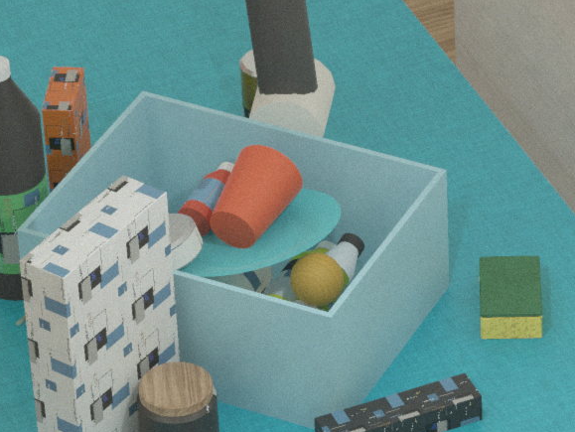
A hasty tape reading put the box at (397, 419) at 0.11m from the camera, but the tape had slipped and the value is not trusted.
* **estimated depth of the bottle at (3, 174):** 4.6m
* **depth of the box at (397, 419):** 4.45m
